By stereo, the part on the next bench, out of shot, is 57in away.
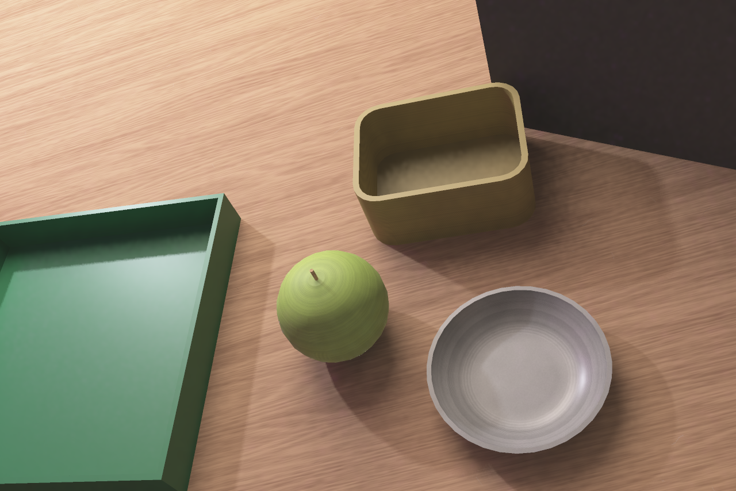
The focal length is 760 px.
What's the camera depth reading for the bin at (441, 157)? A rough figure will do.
24in, roughly.
